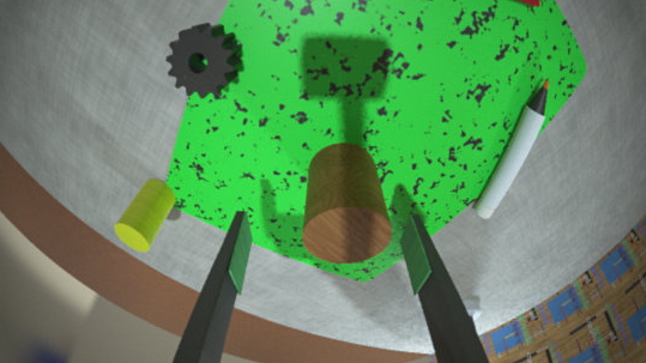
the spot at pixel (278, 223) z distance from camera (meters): 0.211
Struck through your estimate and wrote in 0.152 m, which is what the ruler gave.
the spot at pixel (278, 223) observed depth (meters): 0.152
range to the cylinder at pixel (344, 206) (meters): 0.084
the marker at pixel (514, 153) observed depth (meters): 0.107
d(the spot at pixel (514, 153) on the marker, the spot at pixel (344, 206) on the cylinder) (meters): 0.098
